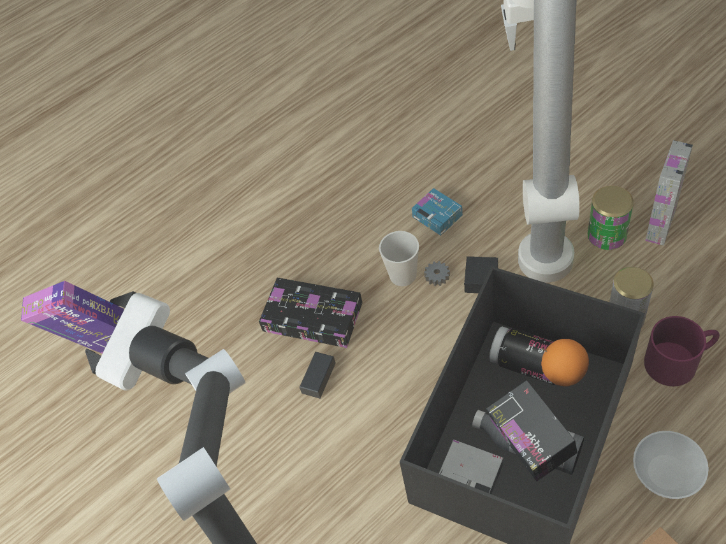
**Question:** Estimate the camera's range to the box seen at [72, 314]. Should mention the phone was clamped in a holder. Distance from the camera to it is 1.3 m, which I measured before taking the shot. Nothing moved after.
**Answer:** 1.3 m

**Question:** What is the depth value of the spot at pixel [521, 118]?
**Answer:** approx. 1.968 m

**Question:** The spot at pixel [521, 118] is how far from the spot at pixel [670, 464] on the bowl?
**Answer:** approx. 0.834 m

